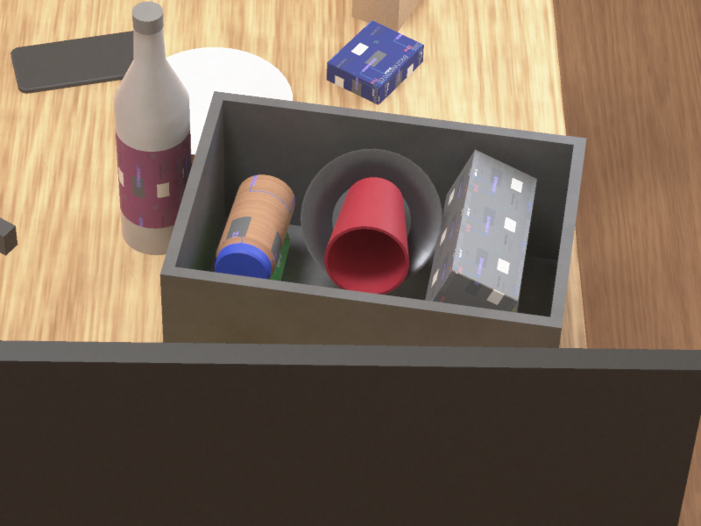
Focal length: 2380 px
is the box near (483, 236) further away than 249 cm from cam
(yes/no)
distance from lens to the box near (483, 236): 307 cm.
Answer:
yes
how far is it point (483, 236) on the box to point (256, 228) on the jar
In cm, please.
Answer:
approx. 30 cm
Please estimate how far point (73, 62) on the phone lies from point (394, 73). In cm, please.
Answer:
approx. 49 cm
